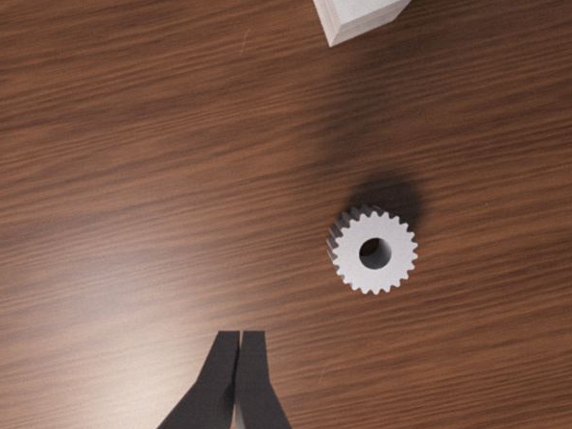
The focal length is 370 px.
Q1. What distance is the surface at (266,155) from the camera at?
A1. 17.6 centimetres.

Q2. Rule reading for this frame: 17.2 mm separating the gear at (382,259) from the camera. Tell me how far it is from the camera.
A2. 17.2 mm can't be right. It looks like about 17.2 centimetres.

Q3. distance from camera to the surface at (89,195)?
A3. The surface at (89,195) sits about 17.7 centimetres away.

